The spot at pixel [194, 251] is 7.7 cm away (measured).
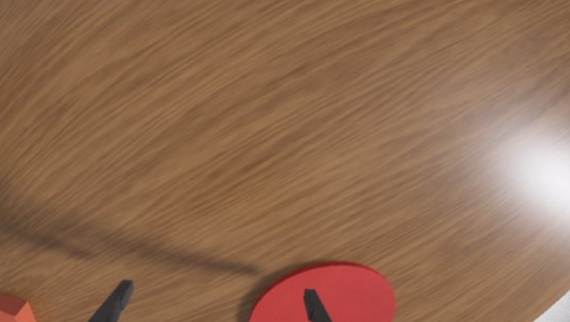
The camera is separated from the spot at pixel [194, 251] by 7.7 cm.
